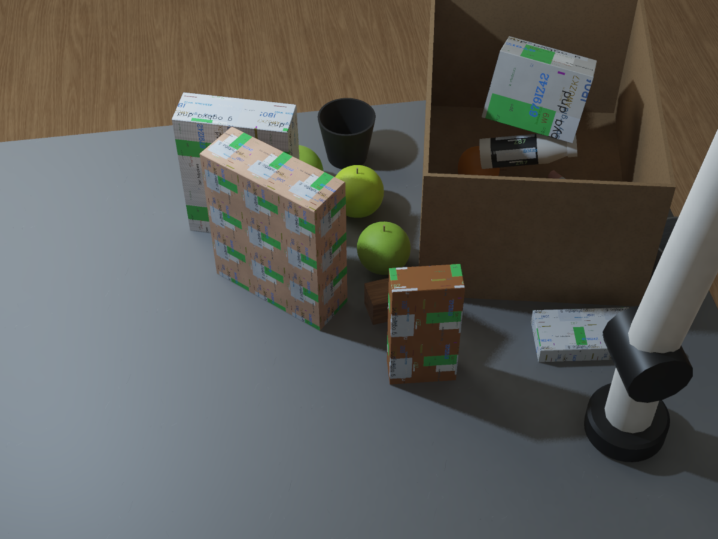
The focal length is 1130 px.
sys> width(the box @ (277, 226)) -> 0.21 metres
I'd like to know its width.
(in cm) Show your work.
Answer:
True size ≈ 21.0 cm, as given
No estimate is needed, so the answer is 21.0 cm.
